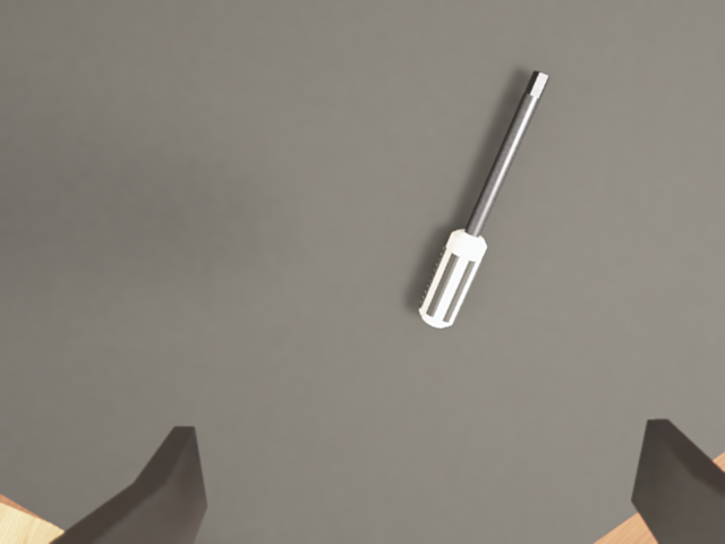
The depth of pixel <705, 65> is 23.6 centimetres.
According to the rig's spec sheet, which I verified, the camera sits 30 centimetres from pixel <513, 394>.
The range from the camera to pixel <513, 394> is 30 centimetres.
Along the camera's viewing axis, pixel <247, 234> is 26.5 centimetres out.
